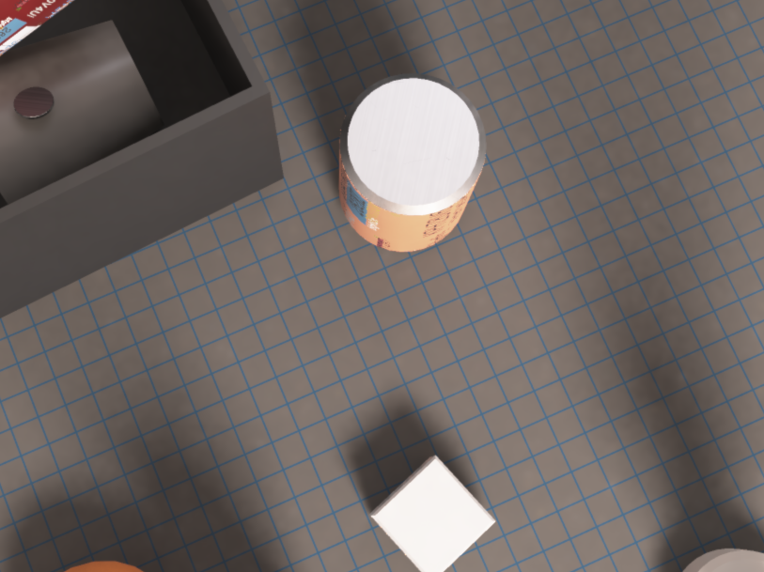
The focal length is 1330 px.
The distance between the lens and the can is 0.66m.
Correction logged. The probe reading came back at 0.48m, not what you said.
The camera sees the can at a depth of 0.48m.
